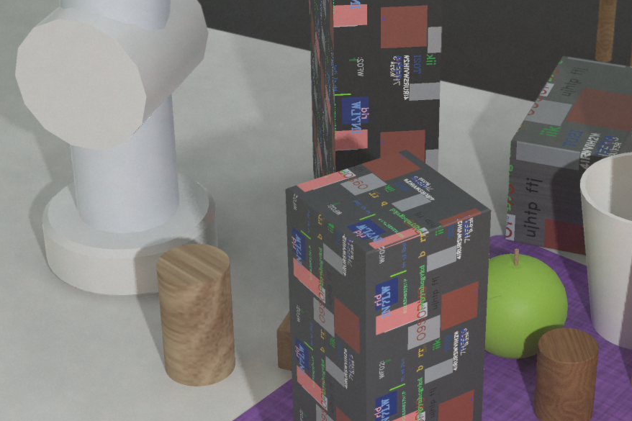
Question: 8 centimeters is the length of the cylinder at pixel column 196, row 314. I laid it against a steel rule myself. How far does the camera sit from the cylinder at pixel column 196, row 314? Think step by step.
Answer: True size: about 8.0 cm (given)
Edge pixels: (191, 244), (203, 385)
Size in pixels = sqrt((203 - 191)^2 + (385 - 244)^2) = 142 px
Focal length: about 1600 px
Distance = focal length * true size / size in pixels = 1600 * 8.0 / 142 = 90.1 cm
